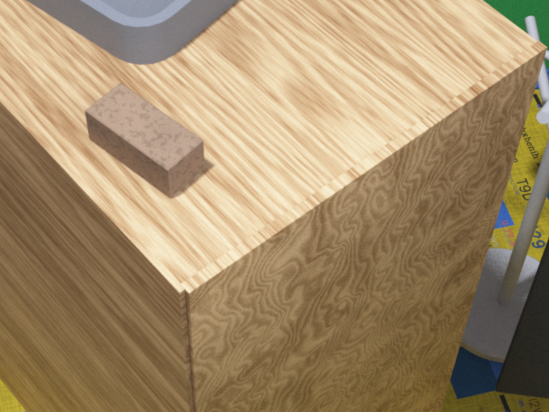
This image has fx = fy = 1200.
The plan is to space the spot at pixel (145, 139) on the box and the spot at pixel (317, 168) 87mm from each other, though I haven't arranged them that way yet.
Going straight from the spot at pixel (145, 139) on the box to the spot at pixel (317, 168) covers 98mm.
